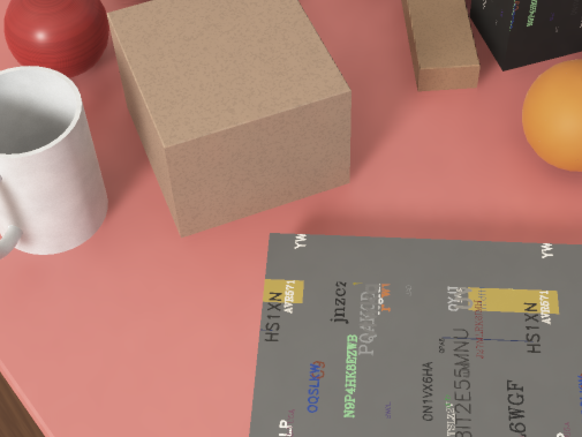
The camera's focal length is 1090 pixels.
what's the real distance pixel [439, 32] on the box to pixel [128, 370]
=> approx. 0.335 metres
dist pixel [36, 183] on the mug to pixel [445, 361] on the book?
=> approx. 0.265 metres
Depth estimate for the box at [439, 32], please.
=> approx. 0.796 metres
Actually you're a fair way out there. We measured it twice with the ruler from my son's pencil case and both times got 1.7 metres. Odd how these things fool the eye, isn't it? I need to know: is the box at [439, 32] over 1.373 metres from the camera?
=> yes
